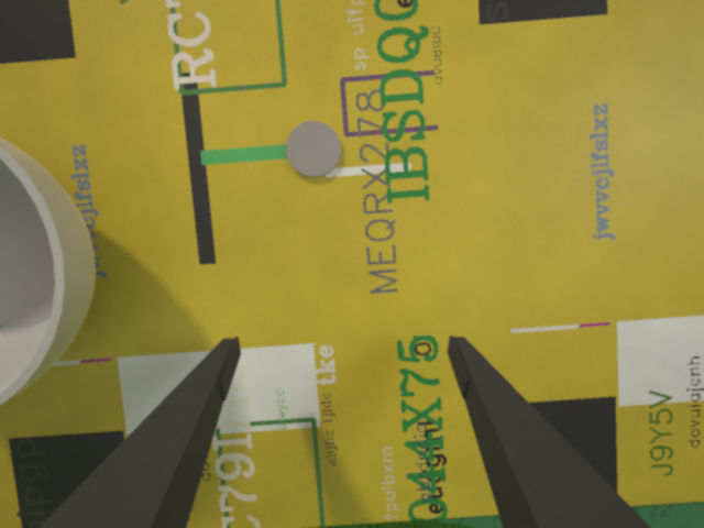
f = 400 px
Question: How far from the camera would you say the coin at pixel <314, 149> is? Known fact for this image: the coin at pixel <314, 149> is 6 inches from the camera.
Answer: 6 inches

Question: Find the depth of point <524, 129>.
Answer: 6 inches

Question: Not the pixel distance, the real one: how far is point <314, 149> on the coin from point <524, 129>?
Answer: 3 inches

